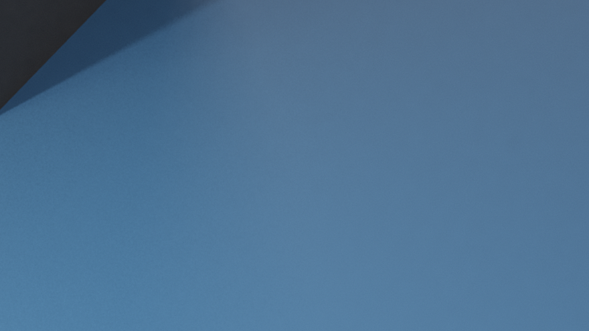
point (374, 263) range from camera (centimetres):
87.4
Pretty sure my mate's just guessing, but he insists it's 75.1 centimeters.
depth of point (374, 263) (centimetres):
87.4
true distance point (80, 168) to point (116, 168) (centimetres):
2.4
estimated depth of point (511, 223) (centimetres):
91.5
